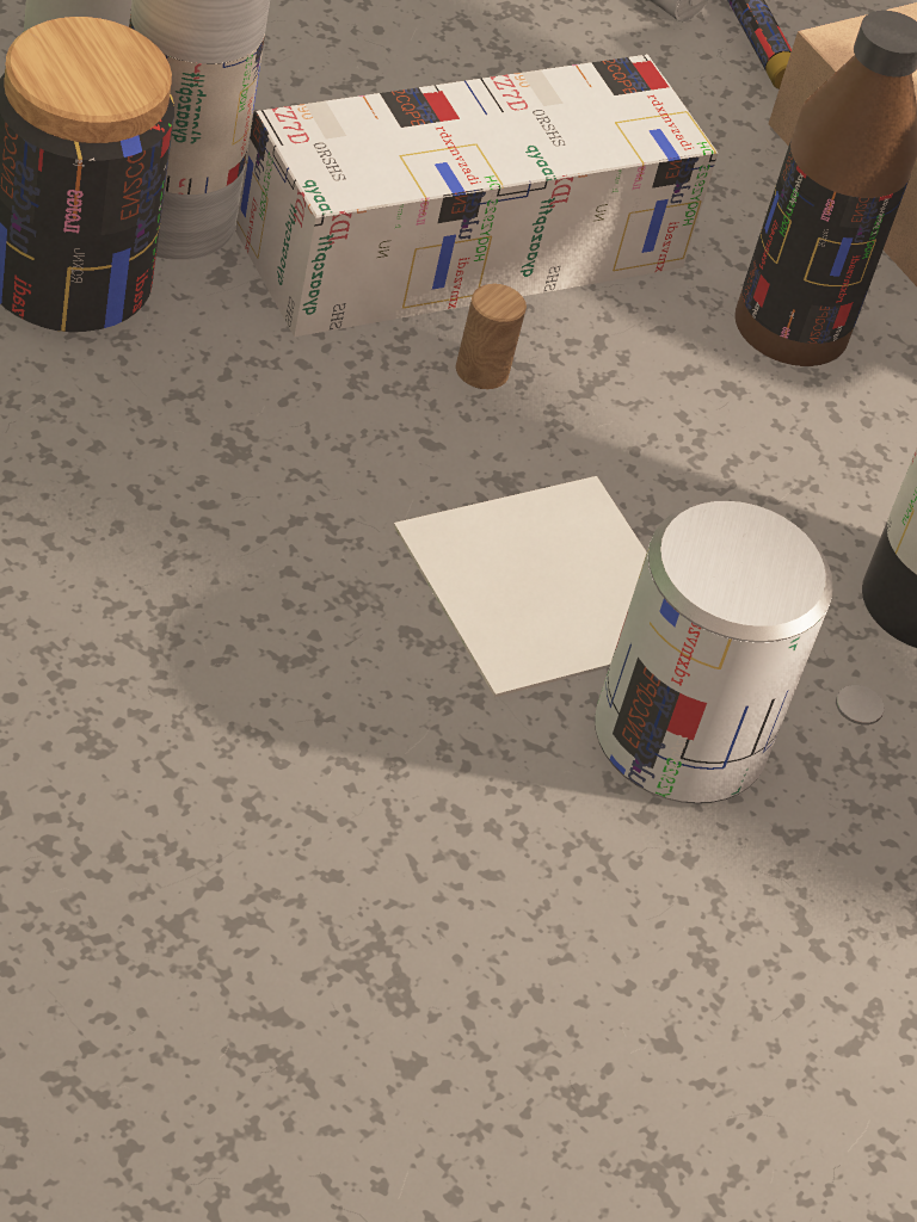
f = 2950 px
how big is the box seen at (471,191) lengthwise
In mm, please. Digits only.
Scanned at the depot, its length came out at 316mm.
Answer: 316
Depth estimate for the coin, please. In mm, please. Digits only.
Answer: 1750
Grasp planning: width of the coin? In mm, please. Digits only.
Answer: 28
